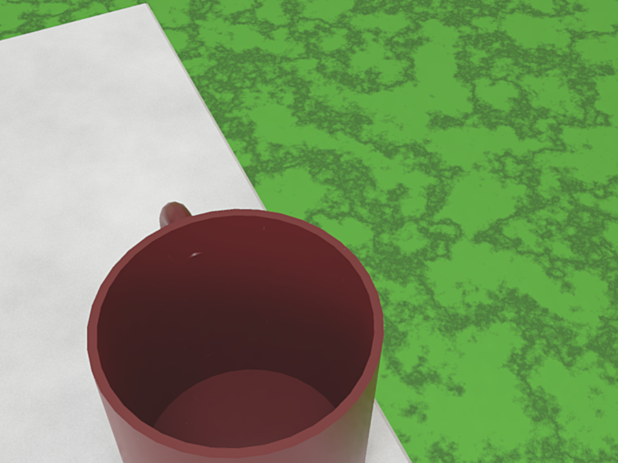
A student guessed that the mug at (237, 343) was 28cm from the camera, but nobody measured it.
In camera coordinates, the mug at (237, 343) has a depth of 36.1cm.
